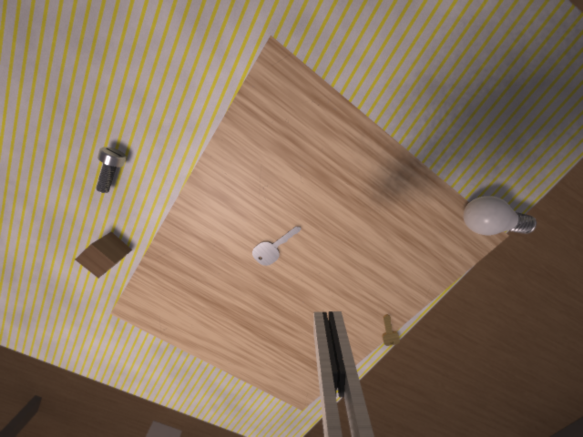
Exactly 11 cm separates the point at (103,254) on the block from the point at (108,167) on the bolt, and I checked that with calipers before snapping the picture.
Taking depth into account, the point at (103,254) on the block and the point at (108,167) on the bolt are 11 cm apart.
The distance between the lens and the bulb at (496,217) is 28 cm.
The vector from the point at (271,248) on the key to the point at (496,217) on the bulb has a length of 26 cm.
